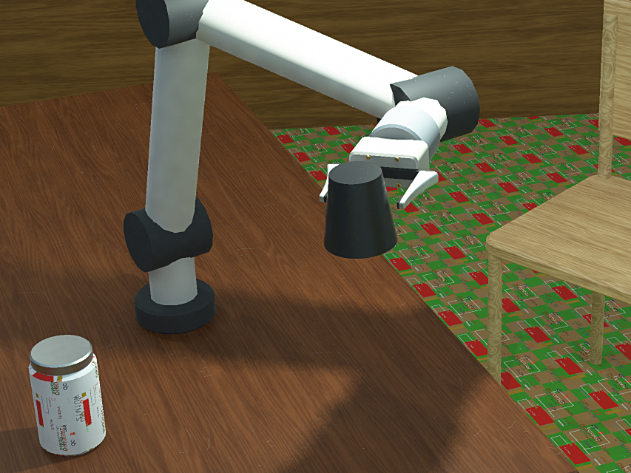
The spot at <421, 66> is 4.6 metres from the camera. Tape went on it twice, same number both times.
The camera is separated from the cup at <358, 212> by 1.6 metres.
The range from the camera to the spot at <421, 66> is 4.6 metres.
